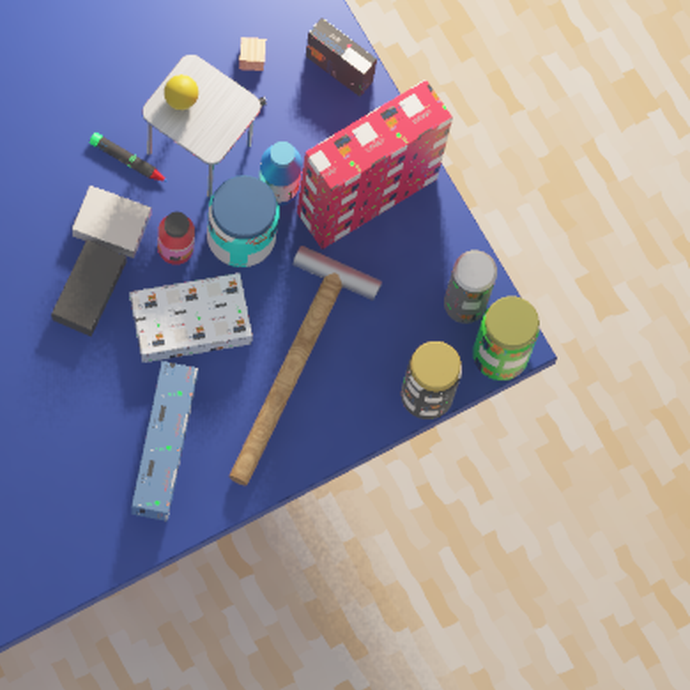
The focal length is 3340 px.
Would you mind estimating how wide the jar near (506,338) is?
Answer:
0.2 feet
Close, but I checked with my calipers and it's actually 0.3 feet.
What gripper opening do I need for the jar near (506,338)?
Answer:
0.3 feet
